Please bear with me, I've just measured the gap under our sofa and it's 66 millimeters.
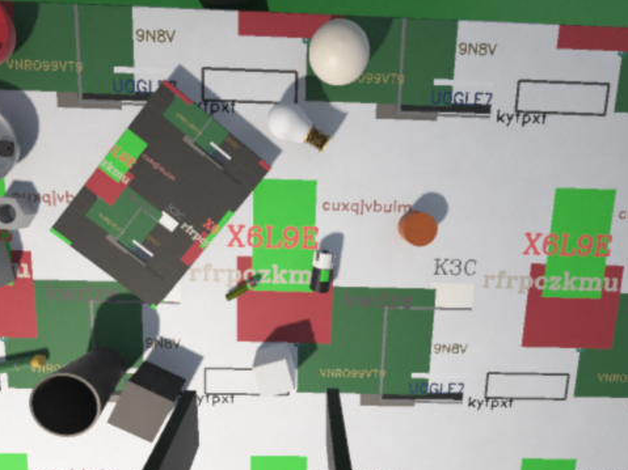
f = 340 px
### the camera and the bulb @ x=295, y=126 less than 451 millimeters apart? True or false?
True

